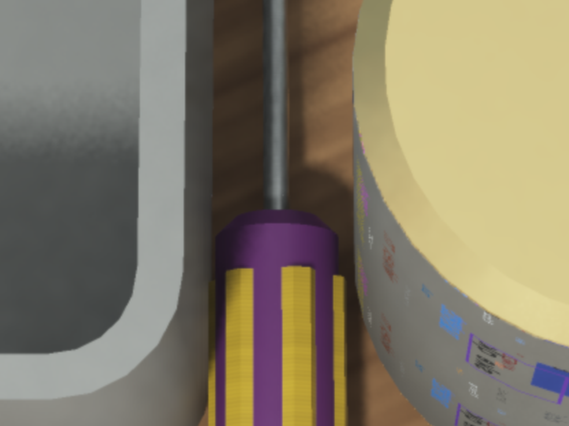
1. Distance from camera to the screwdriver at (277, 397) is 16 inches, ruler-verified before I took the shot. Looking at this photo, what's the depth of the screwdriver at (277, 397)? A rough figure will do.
16 inches.
